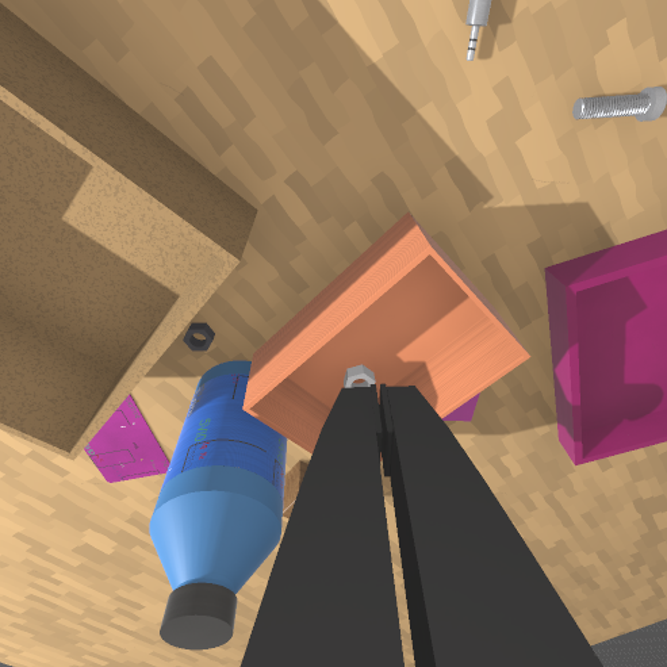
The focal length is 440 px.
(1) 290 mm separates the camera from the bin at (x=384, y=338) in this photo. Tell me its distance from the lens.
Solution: It's 290 mm away.
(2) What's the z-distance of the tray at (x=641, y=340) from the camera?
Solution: The camera is 300 mm from the tray at (x=641, y=340).
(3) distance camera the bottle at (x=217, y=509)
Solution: 206 mm from the camera.
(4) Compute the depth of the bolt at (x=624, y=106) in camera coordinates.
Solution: Depth: 211 mm.
